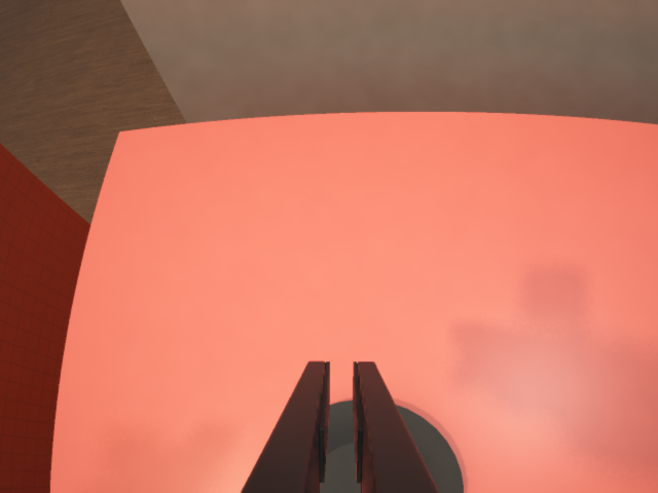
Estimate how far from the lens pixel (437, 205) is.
The camera is separated from pixel (437, 205) by 396 mm.
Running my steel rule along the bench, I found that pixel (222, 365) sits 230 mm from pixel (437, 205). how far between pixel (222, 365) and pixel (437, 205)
The straight-line distance between pixel (222, 365) and pixel (437, 205) is 230 mm.
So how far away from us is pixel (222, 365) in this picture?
Measured from the camera, pixel (222, 365) is 352 mm away.
